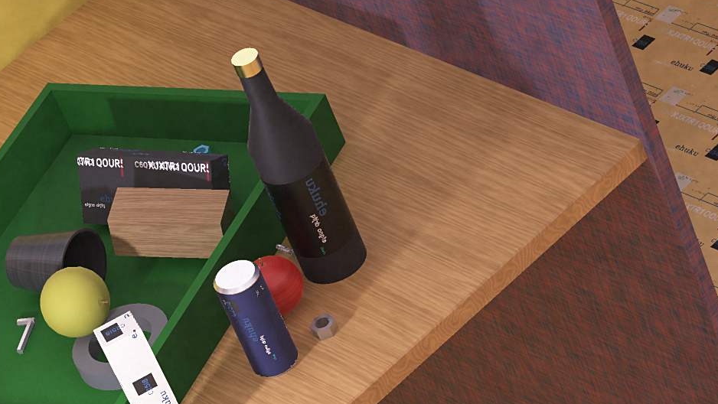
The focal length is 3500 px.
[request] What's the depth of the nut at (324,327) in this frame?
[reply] roughly 3.86m
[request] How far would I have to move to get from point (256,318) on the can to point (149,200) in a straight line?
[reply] roughly 0.29m
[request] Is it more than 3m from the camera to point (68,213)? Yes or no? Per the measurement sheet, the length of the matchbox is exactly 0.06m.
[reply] yes
